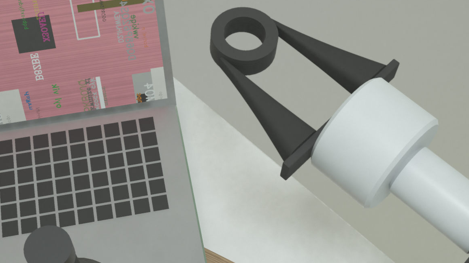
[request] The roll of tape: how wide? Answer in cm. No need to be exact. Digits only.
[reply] 5
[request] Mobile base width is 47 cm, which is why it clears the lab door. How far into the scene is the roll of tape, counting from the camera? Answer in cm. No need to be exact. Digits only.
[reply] 64
